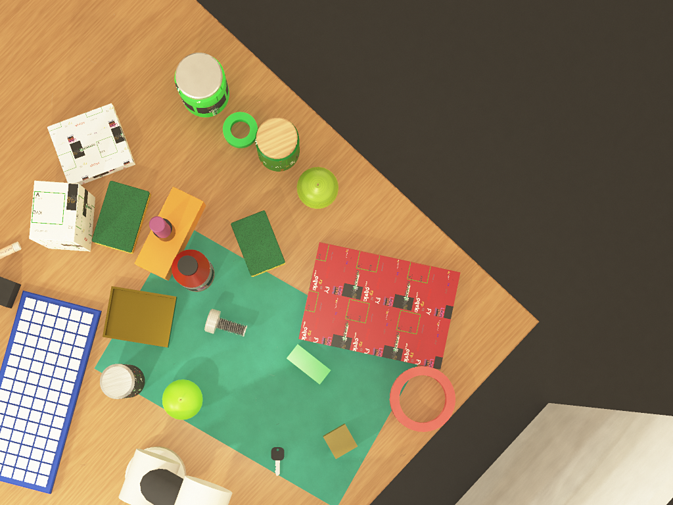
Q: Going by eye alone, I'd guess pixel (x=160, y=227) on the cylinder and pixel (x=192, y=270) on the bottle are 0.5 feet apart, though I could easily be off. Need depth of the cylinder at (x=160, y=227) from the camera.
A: About 6.5 feet.
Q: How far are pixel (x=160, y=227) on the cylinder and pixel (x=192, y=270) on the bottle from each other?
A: About 0.3 feet.
